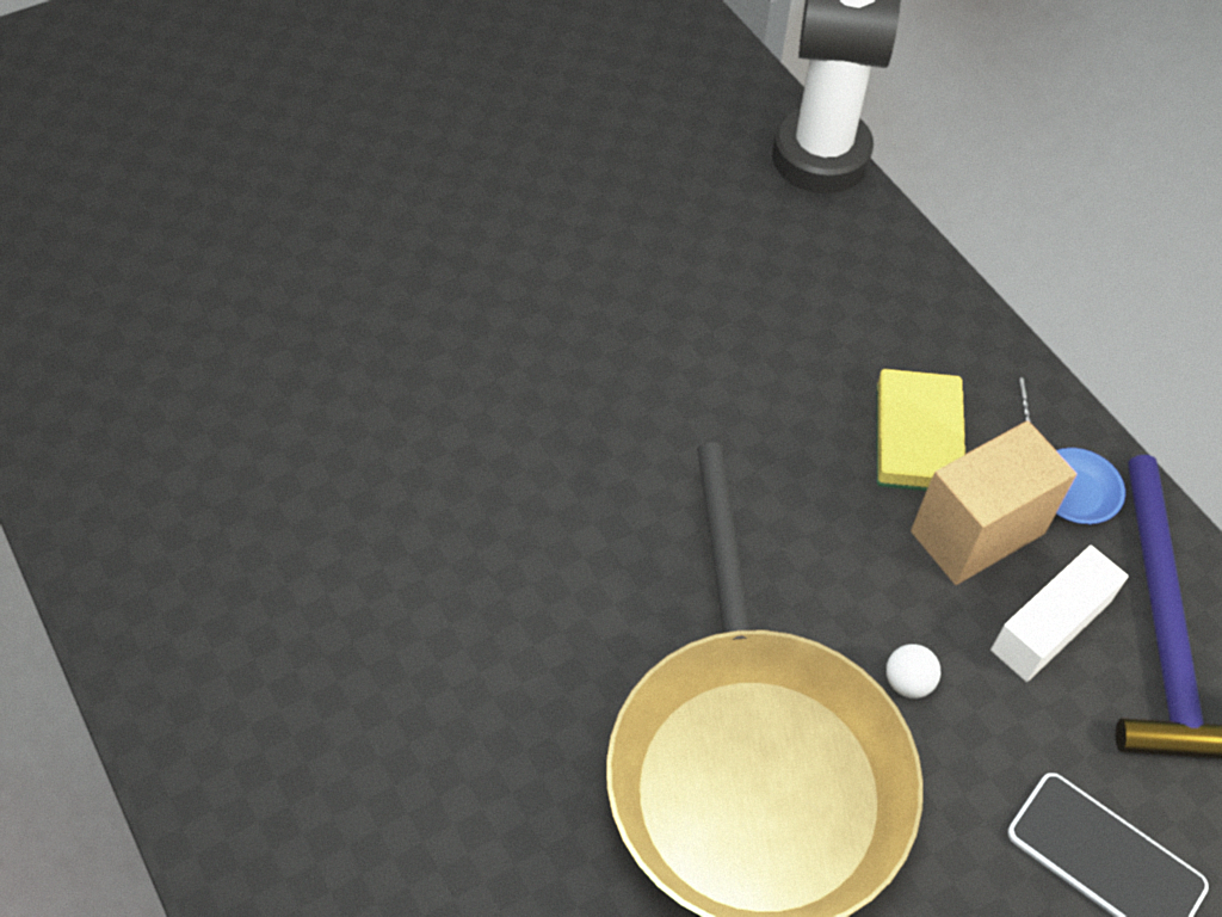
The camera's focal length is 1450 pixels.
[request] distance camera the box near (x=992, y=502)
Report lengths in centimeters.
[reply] 118cm
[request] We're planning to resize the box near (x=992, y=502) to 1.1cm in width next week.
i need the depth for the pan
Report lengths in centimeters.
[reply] 115.1cm
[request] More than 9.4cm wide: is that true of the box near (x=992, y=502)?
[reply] yes
